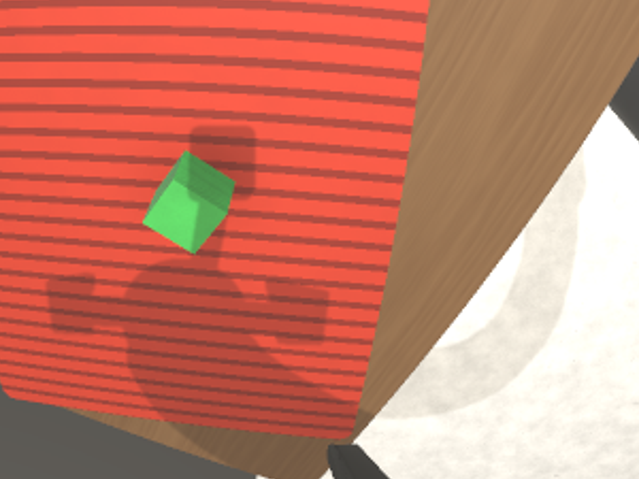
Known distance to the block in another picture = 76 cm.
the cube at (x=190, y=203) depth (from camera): 40.9 cm.
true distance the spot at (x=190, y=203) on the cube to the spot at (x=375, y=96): 13.6 cm.
